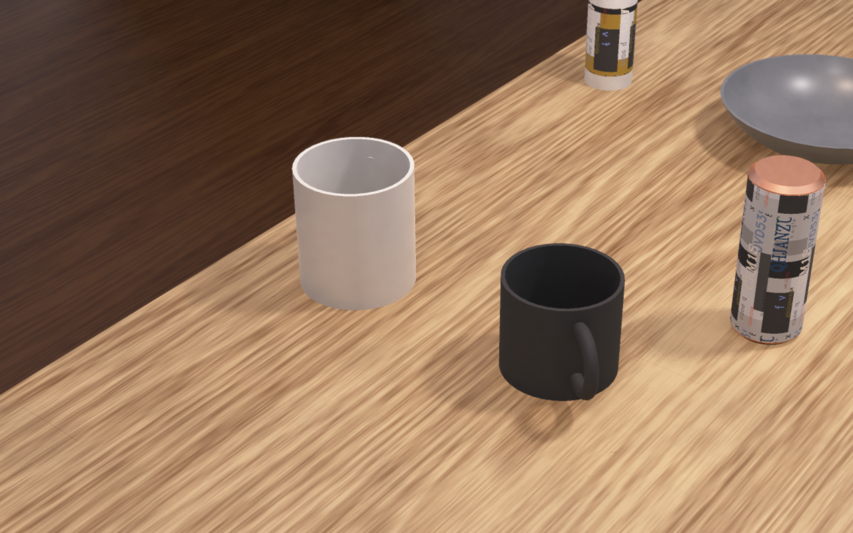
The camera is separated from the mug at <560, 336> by 99.1 cm.
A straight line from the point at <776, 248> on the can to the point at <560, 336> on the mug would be 16.9 cm long.
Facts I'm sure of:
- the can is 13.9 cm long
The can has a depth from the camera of 102.2 cm.
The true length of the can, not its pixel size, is 13.9 cm.
